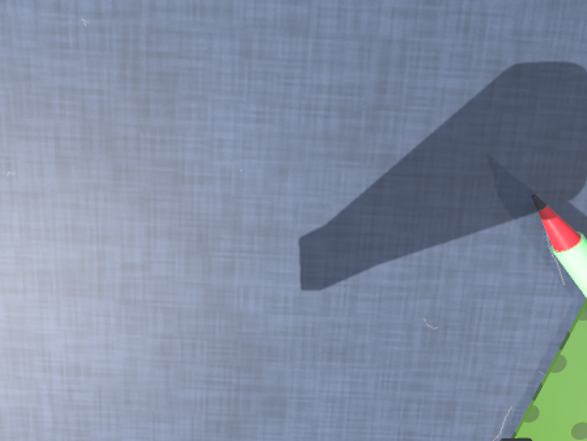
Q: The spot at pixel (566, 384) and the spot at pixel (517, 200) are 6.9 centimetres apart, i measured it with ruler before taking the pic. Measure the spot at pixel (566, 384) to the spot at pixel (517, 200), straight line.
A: No need to estimate: it's 6.9 centimetres.
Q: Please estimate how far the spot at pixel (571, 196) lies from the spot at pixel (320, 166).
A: It comes to 8.2 centimetres.
